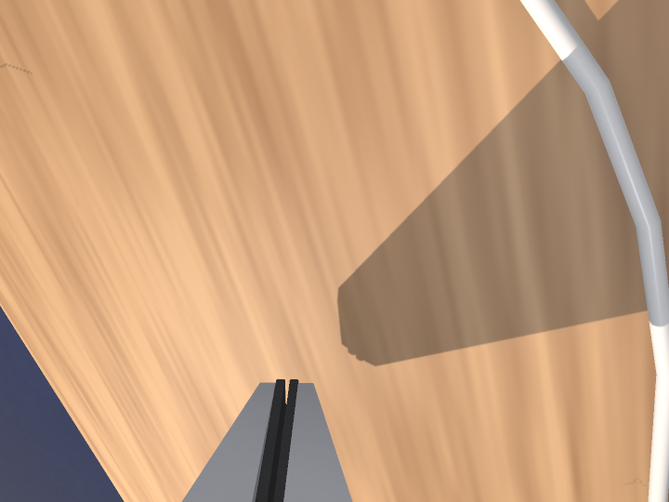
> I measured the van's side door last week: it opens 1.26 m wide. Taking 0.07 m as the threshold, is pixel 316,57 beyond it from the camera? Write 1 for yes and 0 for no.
1
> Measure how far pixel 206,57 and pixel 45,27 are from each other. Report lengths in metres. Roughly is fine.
0.05
